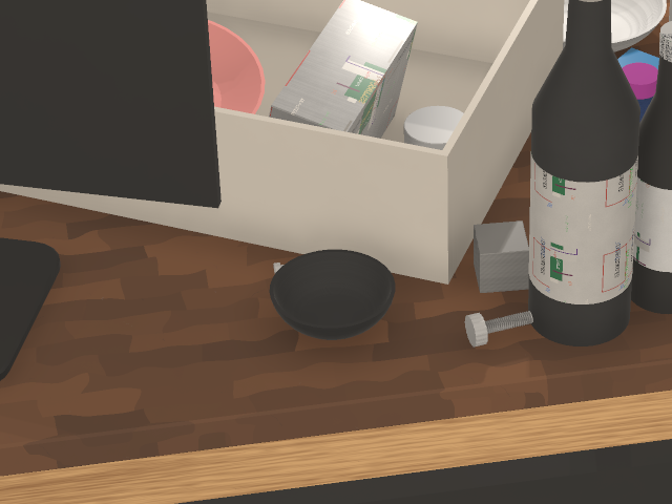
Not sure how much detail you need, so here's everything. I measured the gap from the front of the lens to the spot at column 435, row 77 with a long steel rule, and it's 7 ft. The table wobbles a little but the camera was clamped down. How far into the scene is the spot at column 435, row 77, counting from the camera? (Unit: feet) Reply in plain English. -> I'll go with the given 7 ft.
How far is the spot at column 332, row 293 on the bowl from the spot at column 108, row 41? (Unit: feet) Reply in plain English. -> I get 1 ft.
